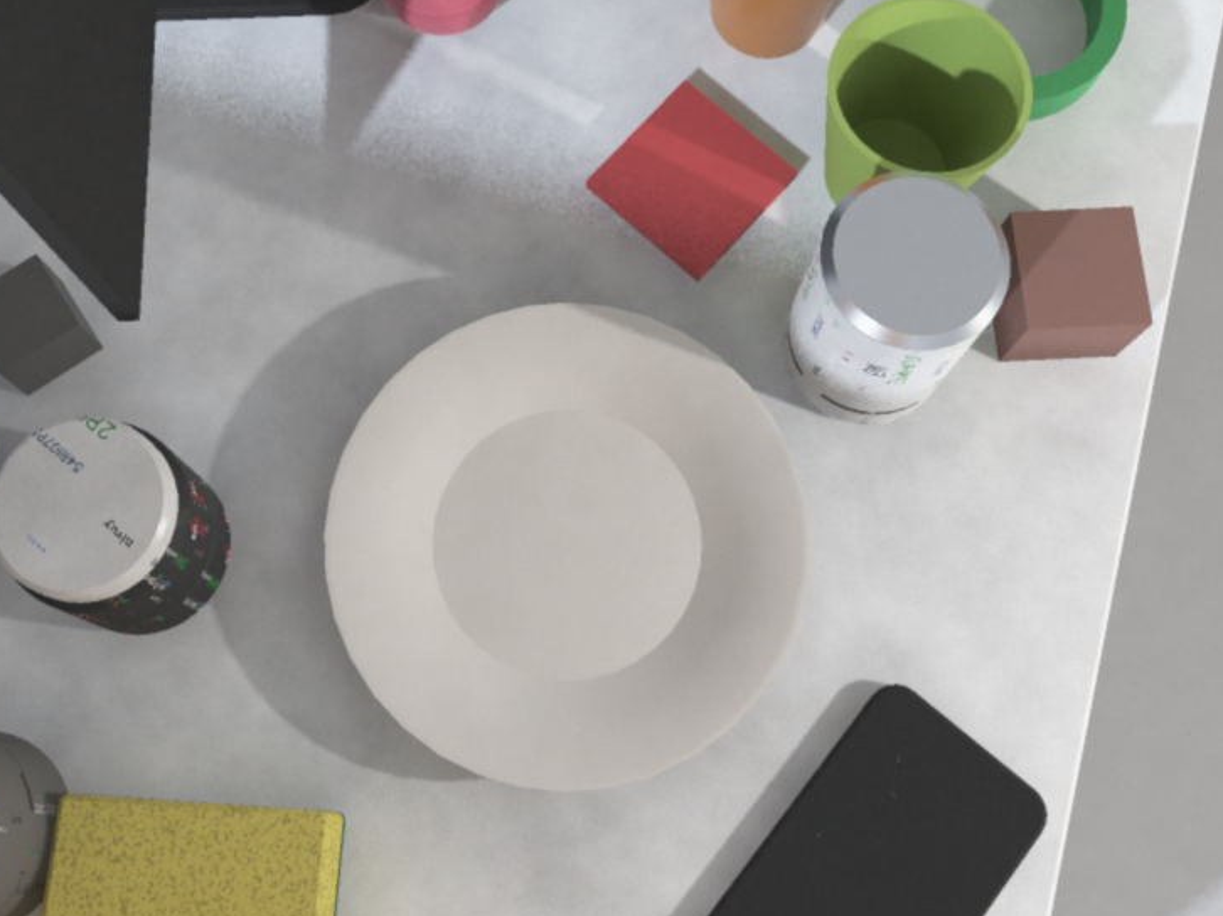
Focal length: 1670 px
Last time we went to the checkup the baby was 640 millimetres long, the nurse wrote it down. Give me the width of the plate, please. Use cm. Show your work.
Distance from the camera ≈ 64.9 cm
Edges: (395, 375), (738, 718)
Span in pixels = √((738 − 395)² + (718 − 375)²) = 485 px
Real span = distance from the camera × span in pixels / focal length = 64.9 × 485 / 1670 = 18.8 cm
